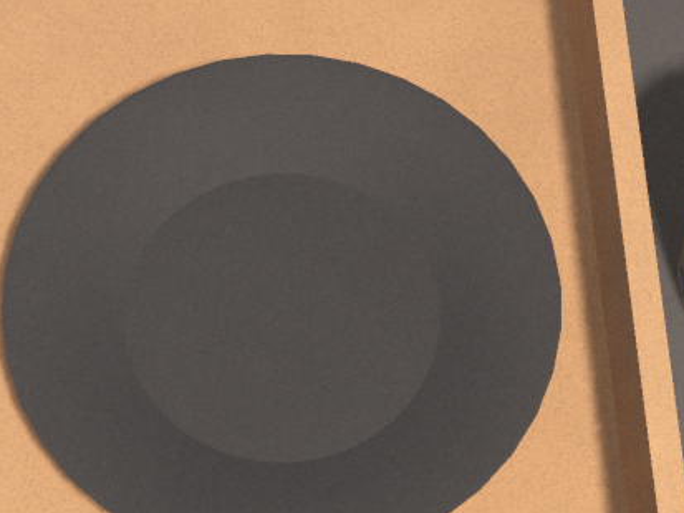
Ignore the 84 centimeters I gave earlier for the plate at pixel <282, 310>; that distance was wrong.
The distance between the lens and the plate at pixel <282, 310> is 106.3 centimeters.
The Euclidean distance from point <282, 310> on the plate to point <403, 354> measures 4.9 centimeters.
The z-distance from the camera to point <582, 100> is 109.2 centimeters.
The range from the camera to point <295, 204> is 108.2 centimeters.
